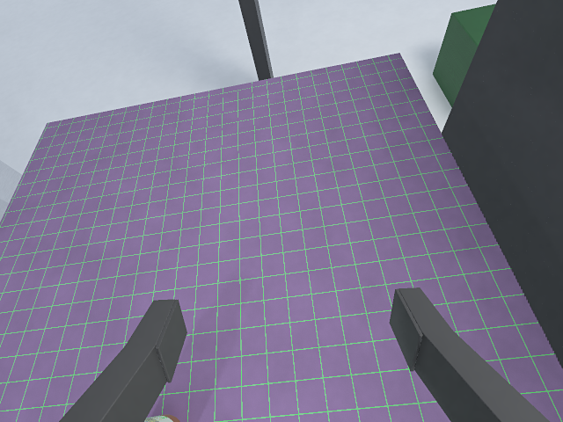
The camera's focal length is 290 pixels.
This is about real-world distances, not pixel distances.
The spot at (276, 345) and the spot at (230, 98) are 47 centimetres apart.
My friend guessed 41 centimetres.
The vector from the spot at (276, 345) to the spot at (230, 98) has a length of 47 centimetres.
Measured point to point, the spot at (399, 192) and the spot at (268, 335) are 27 centimetres apart.
